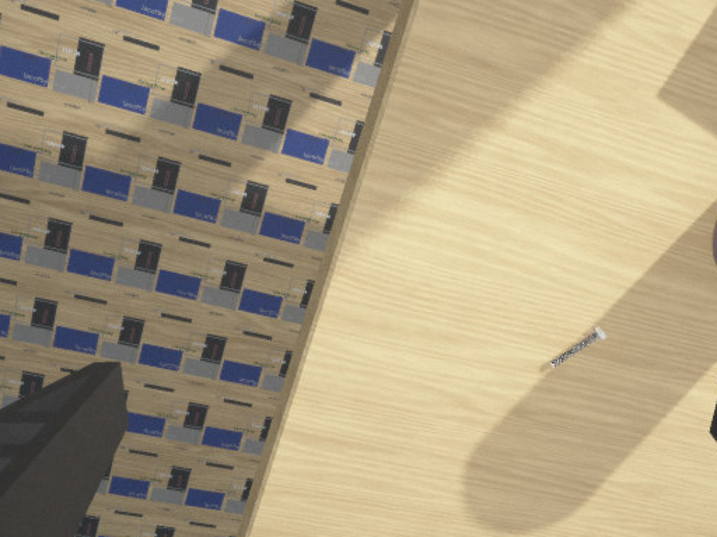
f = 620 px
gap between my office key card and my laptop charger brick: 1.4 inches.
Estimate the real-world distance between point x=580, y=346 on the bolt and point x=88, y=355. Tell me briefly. Estimated: 40.6 inches.
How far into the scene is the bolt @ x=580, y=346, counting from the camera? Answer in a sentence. The bolt @ x=580, y=346 sits about 12 inches away.
